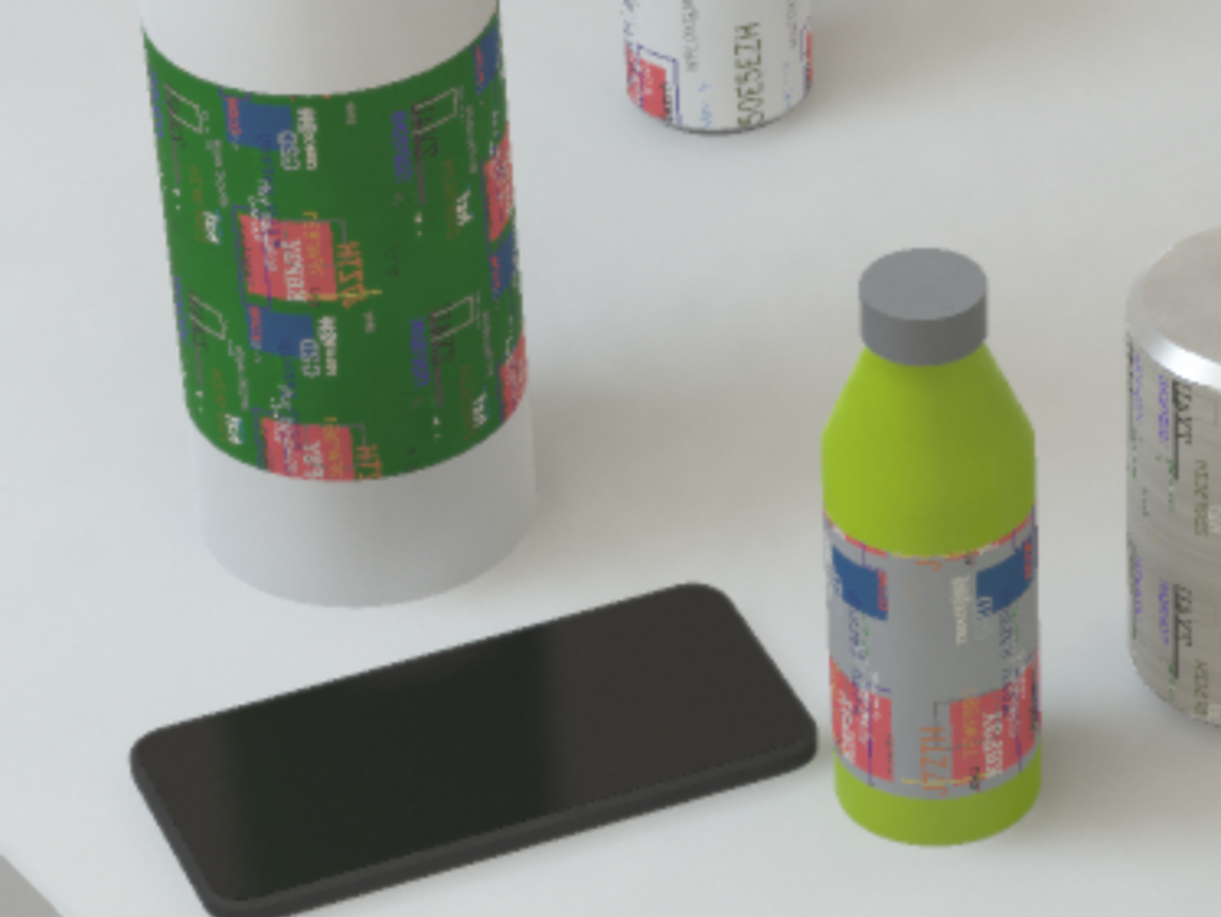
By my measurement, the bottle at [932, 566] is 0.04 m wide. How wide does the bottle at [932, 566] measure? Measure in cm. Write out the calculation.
Real size ~ 4.0 cm (given)
No estimate is needed, so the answer is 4.0 cm.
